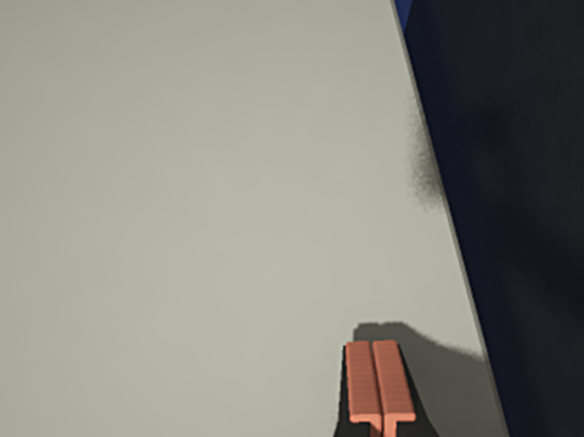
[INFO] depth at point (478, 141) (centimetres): 73.3
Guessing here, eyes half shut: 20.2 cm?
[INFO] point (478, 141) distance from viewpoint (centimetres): 73.3
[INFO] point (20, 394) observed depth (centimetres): 13.7
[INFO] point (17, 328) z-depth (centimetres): 14.2
